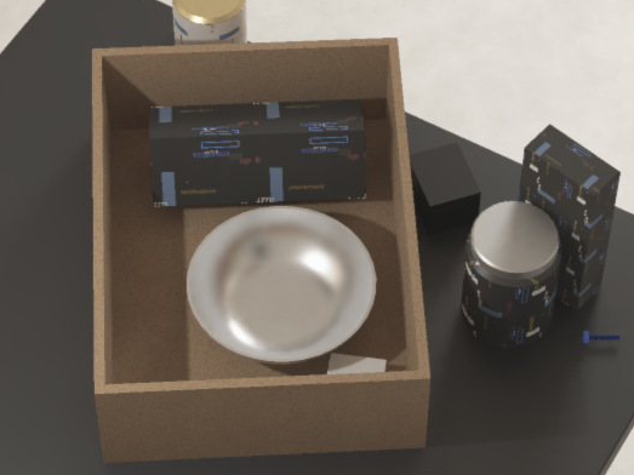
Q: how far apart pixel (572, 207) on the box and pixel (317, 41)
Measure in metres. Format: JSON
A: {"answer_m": 0.33}
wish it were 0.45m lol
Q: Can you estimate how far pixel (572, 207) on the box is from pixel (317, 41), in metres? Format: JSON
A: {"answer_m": 0.33}
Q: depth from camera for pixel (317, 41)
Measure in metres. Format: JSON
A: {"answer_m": 2.42}
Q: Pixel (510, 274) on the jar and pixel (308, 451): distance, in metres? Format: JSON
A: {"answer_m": 0.25}
